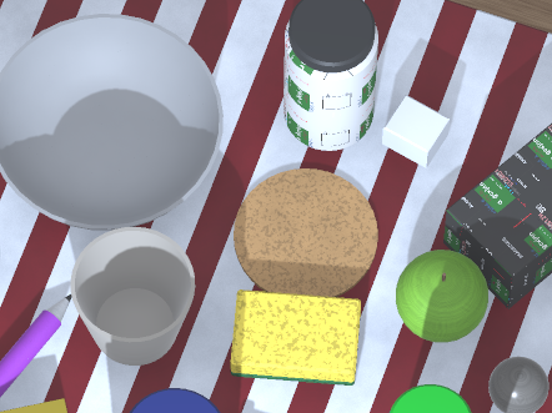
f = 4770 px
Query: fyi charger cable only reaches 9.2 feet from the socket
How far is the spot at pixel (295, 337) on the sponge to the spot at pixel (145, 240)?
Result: 0.4 feet
